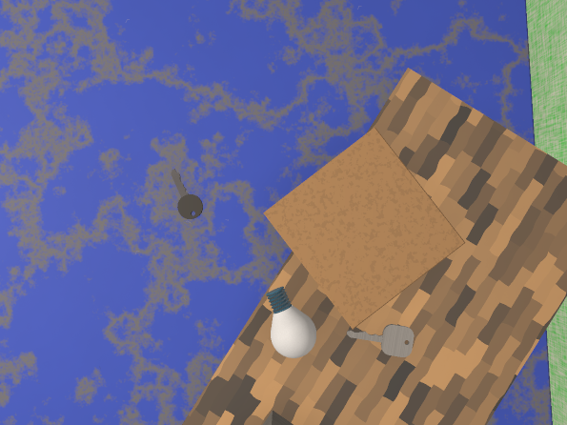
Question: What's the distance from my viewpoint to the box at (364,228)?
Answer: 36.8 centimetres.

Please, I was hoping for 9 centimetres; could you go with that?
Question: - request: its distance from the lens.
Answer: 36.8 centimetres.

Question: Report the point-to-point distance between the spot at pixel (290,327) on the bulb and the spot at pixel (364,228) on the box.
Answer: 9.9 centimetres.

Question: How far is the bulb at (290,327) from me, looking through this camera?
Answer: 39.4 centimetres.

